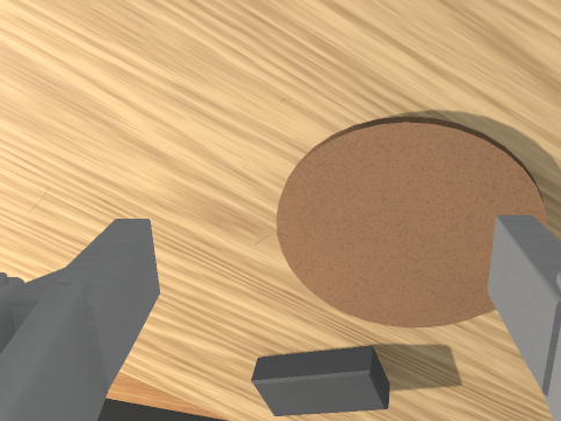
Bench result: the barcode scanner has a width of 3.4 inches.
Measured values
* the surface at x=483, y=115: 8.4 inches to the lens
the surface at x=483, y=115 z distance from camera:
8.4 inches
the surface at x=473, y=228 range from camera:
9.5 inches
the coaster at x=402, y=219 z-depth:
9.7 inches
